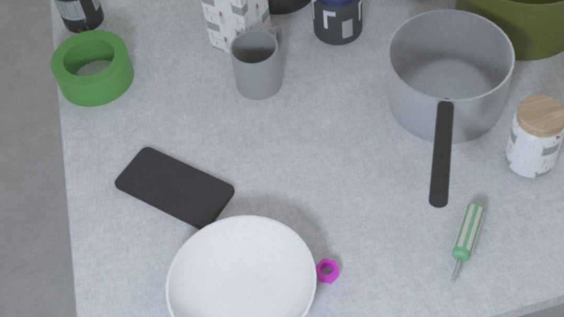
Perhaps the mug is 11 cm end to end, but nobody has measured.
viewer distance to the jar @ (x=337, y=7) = 113 cm
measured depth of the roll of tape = 118 cm
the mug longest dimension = 10 cm
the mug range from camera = 109 cm
